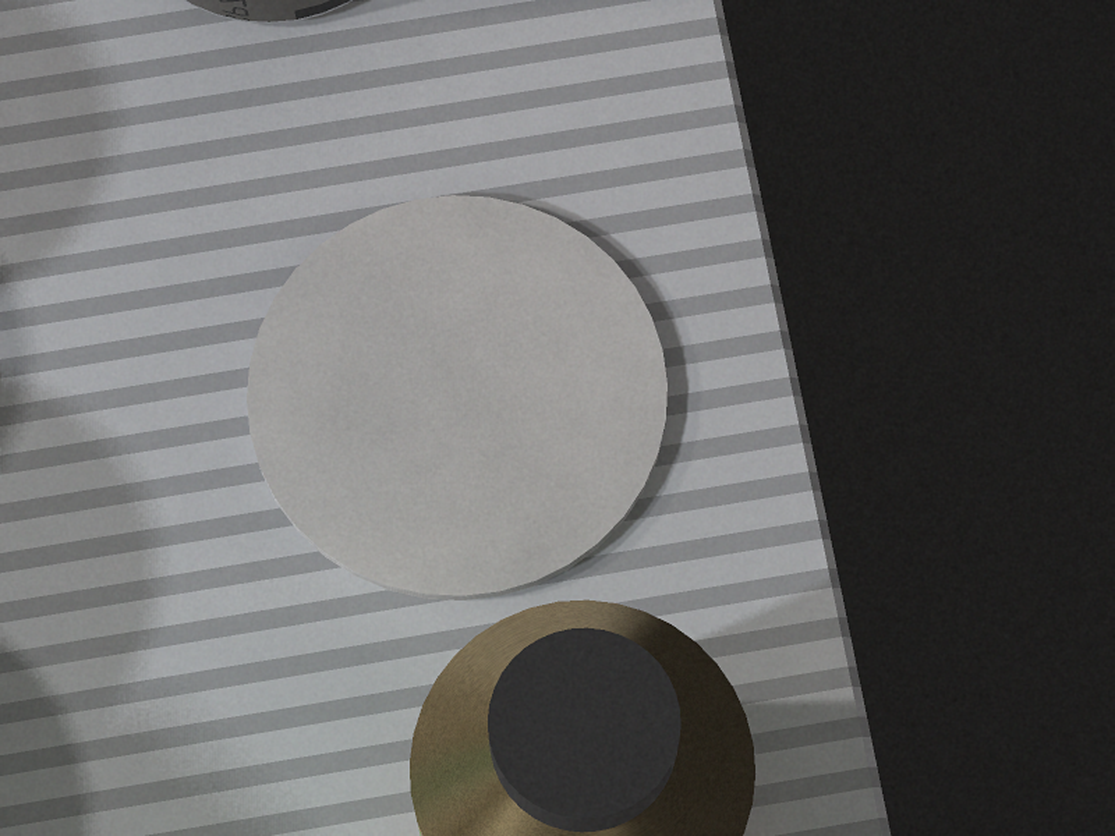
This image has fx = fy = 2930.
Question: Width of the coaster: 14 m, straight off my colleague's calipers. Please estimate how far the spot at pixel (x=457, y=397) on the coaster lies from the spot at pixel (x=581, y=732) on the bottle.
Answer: 0.156 m or so.

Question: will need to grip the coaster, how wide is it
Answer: Roughly 0.086 m. The 14 m figure must have the wrong number or unit.

